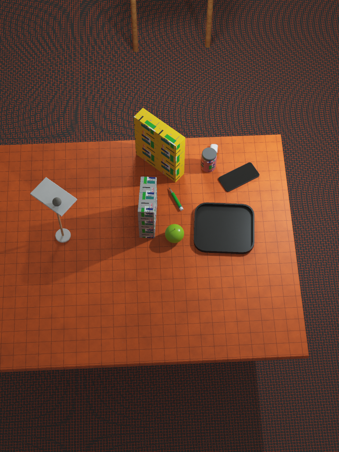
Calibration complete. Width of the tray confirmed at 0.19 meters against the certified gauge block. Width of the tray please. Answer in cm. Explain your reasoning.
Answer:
Real span ≈ 19.0 cm (given)
No estimate is needed, so the answer is 19.0 cm.
